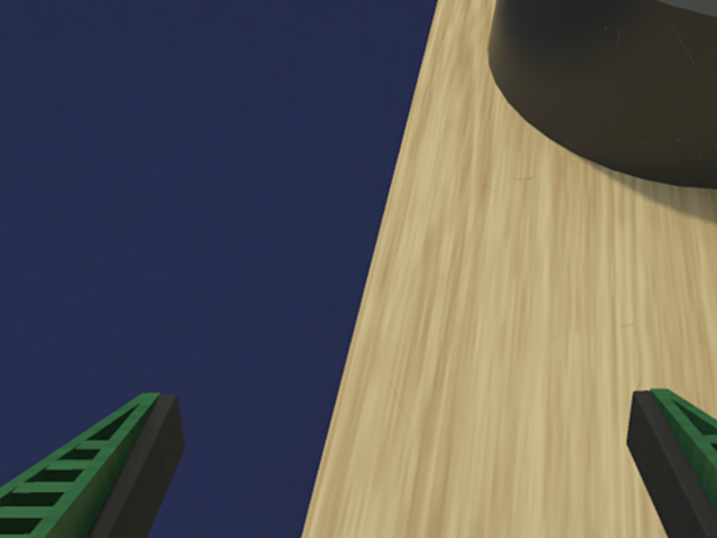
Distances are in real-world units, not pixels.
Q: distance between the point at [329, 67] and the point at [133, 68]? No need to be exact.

The distance is about 14 in.

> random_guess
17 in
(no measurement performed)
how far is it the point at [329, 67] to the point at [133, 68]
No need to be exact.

14 in or so.

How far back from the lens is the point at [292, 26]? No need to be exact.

It's 61 in away.

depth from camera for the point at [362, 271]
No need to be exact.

Somewhere near 45 in.

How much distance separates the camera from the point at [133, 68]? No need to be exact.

About 57 in from the camera.

